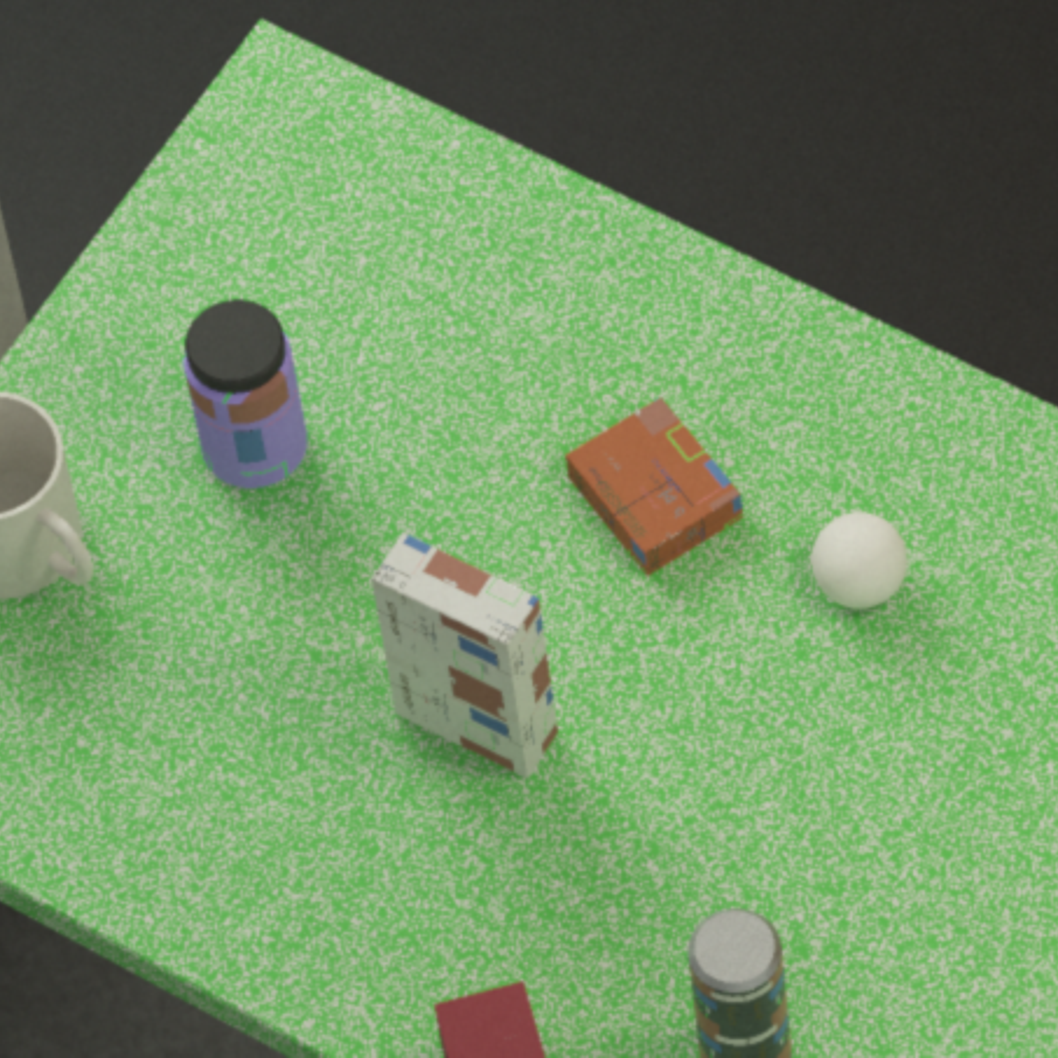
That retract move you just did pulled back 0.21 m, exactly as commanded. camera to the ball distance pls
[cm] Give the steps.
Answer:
Actual span ≈ 5.7 cm
Opposite edges: (826, 527), (894, 595)
Span in pixels = √((894 − 826)² + (595 − 527)²) = 96 px
Focal length ≈ 7690 px
Depth = focal length × actual span ÷ span in pixels = 7690 × 5.7 ÷ 96 = 456.6 cm
